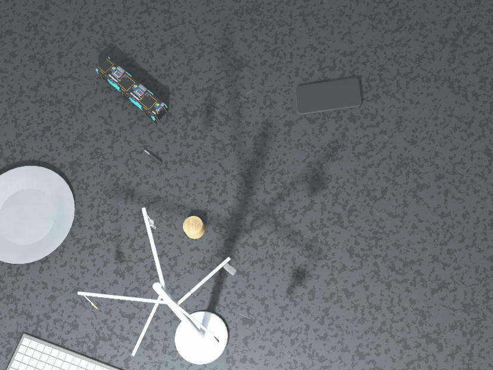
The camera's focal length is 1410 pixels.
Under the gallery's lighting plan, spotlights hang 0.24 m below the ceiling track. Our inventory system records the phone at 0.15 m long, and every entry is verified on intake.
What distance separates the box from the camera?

3.31 m

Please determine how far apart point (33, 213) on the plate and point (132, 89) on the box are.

0.37 m

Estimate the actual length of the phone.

0.15 m

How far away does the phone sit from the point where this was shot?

3.25 m

